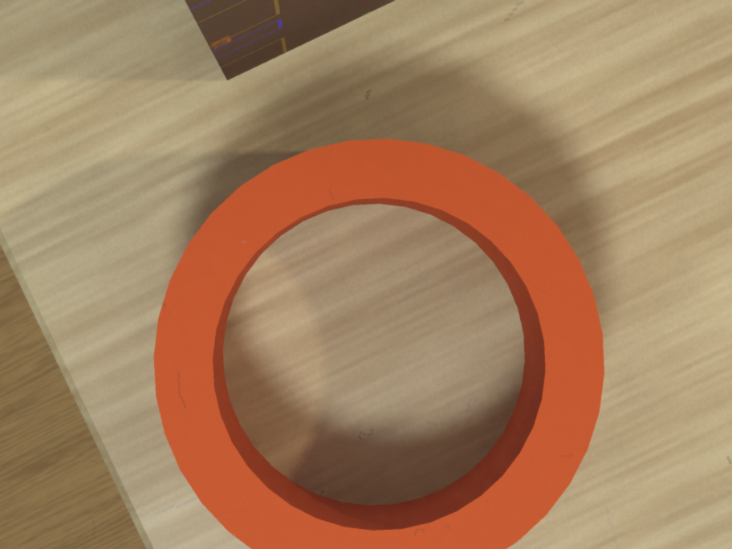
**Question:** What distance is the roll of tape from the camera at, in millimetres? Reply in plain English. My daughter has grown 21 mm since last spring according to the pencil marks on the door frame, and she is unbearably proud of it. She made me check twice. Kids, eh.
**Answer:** About 468 mm from the camera.

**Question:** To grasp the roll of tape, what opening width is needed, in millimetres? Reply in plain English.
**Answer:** Looks like 102 mm.

